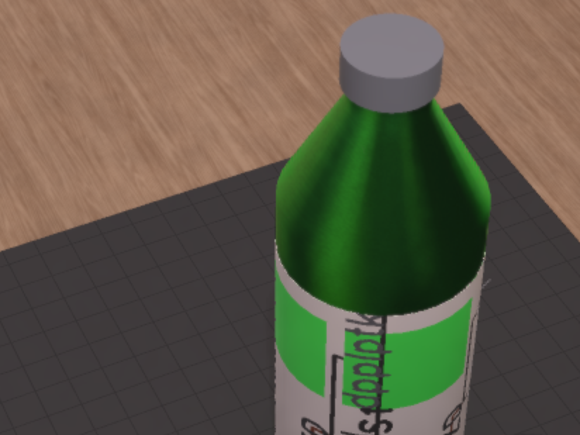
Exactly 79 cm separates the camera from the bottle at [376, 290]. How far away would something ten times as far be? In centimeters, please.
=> 790 cm
